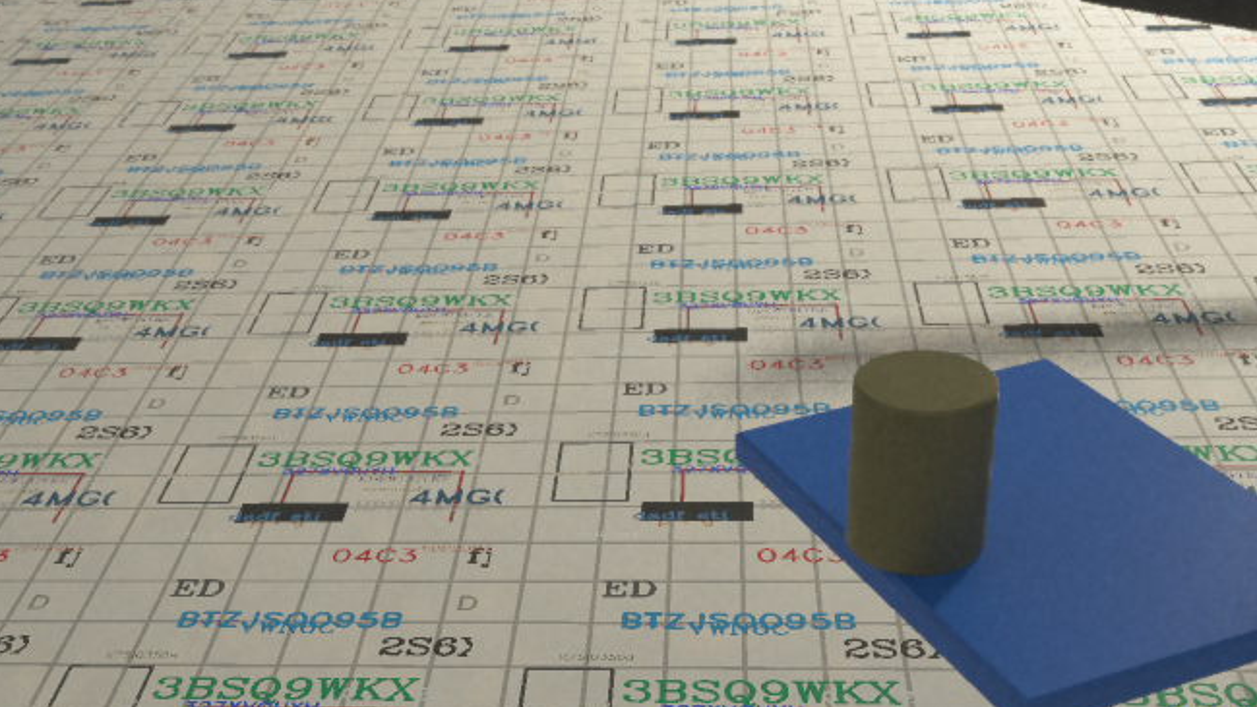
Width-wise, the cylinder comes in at 2.7 cm.
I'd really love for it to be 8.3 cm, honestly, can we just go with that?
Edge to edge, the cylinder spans 2.7 cm.
